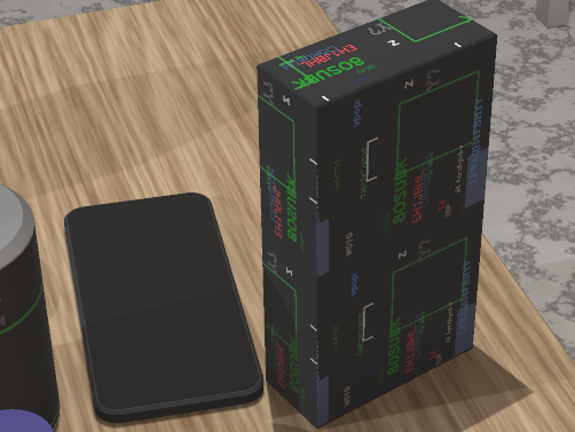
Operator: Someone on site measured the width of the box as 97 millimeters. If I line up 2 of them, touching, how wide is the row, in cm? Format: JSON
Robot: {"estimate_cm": 19.4}
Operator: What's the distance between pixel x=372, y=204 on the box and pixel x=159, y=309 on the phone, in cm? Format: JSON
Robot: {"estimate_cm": 14.9}
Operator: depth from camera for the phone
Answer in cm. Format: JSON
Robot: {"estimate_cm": 72.4}
